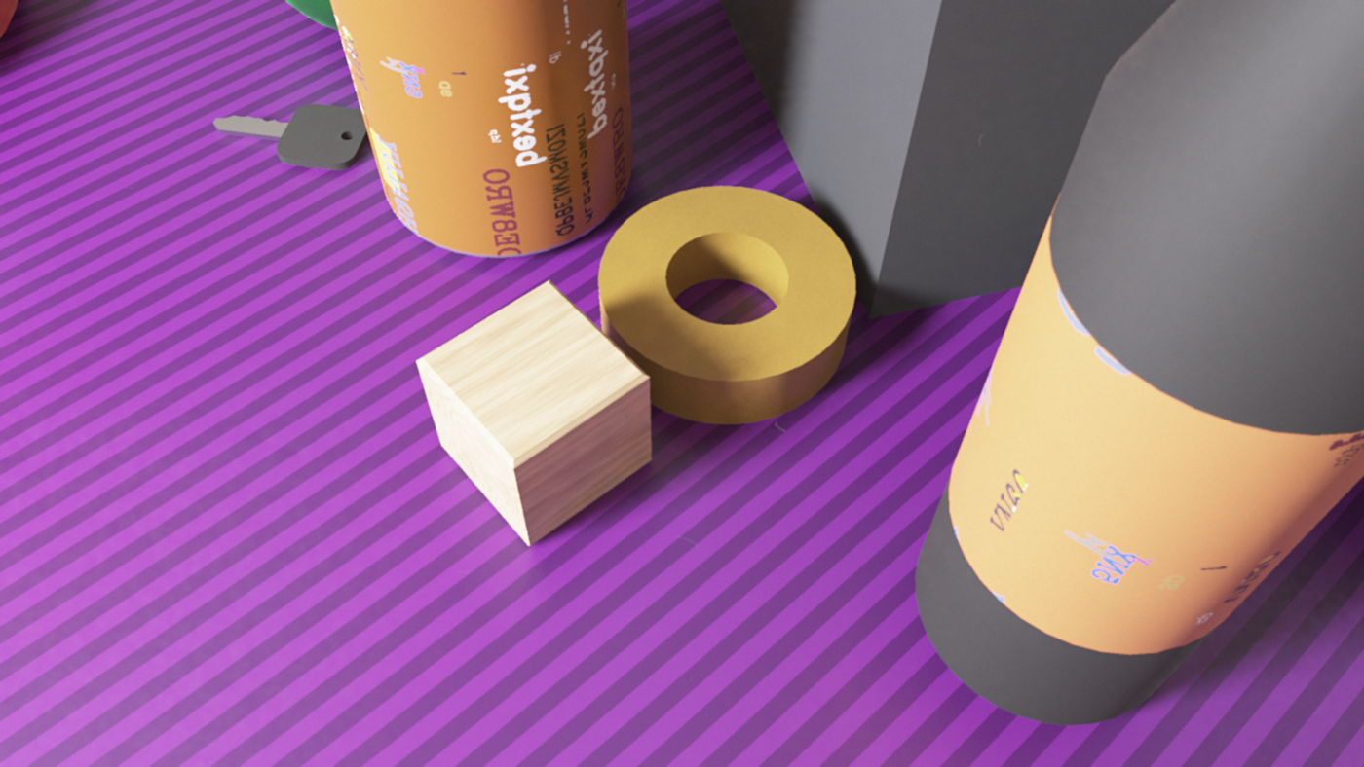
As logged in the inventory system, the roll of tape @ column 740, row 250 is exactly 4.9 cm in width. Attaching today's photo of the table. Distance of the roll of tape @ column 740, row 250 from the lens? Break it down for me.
Real span = 4.9 cm, as given
Opposite edges: (600, 305), (852, 305)
Span in pixels = 852 - 600 = 252 px
Focal length ≈ 1130 px
Distance = focal length × real span / span in pixels = 1130 × 4.9 / 252 = 22.0 cm
